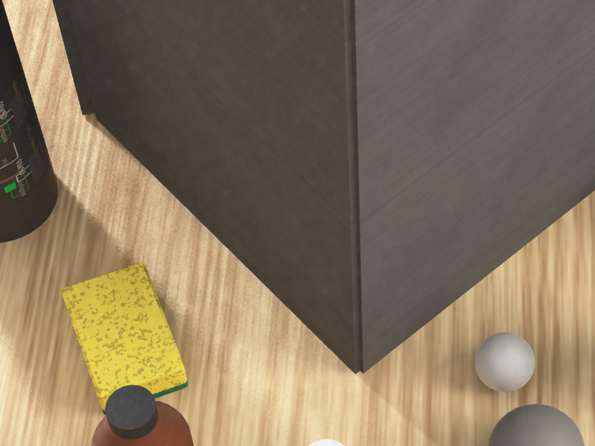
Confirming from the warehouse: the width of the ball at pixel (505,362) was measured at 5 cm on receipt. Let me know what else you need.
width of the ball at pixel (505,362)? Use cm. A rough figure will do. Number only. 5
